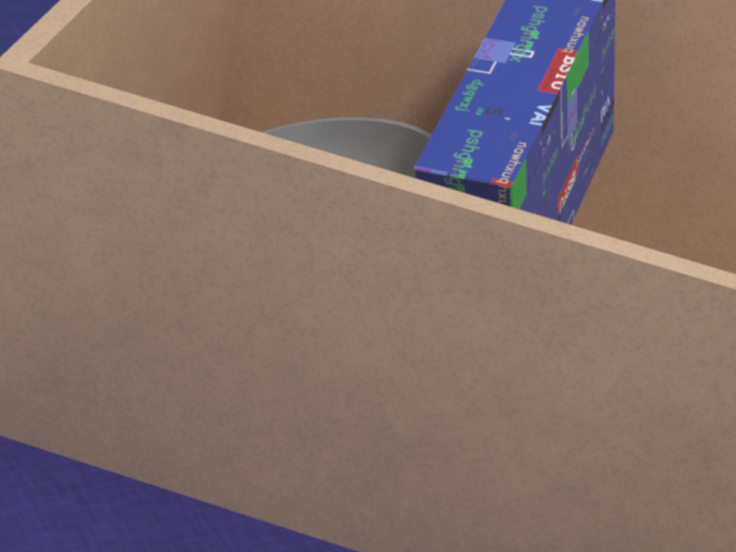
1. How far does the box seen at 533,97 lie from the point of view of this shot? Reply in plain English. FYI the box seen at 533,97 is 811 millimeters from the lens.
Depth: 811 millimeters.
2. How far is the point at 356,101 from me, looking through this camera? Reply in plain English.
It's 966 millimeters away.
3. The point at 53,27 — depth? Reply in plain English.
It's 747 millimeters away.
